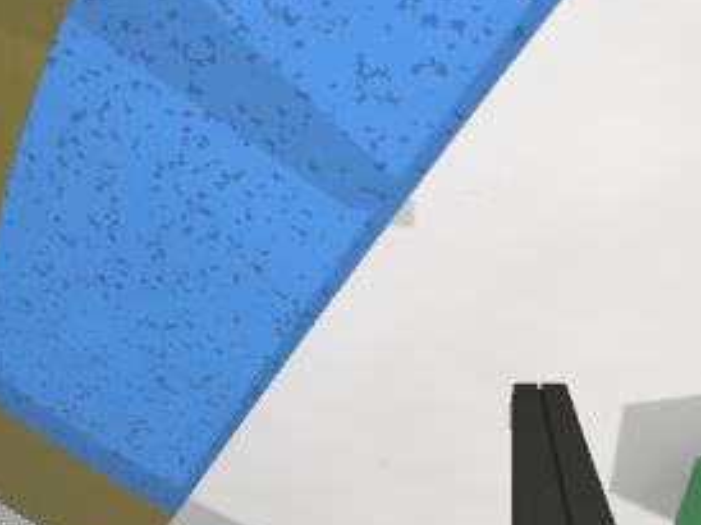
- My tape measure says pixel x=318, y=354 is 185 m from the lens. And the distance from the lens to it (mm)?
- 185 m can't be right. It looks like about 185 mm.
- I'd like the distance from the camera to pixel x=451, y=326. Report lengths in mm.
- Around 170 mm.
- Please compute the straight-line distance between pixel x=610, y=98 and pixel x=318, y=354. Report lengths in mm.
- Around 116 mm.
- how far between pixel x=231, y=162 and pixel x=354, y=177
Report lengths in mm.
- Around 34 mm.
